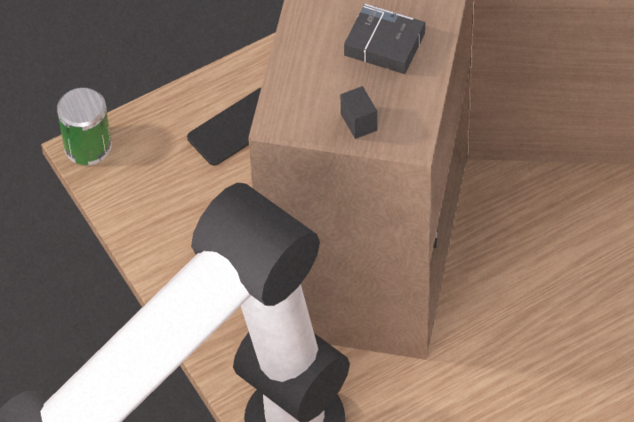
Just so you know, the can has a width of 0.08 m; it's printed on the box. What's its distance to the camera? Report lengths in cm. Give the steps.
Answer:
Physical size = 8.0 cm (from the question)
Edges: (60, 130), (108, 122)
Size in the image = sqrt((108 - 60)**2 + (130 - 122)**2) = 49 px
Focal length ~ 2560 px
Depth = focal length * physical size / size in the image = 2560 * 8.0 / 49 = 418.0 cm
